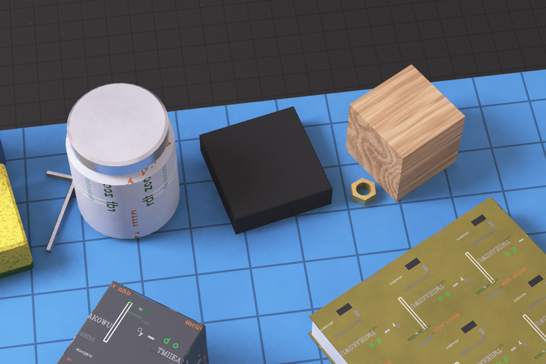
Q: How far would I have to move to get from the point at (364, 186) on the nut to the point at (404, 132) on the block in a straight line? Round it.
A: around 6 cm
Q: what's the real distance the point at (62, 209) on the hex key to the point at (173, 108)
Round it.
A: around 107 cm
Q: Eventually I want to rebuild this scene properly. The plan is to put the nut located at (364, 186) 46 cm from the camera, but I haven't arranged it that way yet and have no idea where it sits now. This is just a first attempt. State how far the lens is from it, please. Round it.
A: around 99 cm
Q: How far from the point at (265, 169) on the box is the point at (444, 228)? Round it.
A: around 13 cm
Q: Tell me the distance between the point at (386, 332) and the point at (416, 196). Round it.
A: around 12 cm
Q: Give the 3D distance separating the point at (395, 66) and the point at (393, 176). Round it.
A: around 113 cm
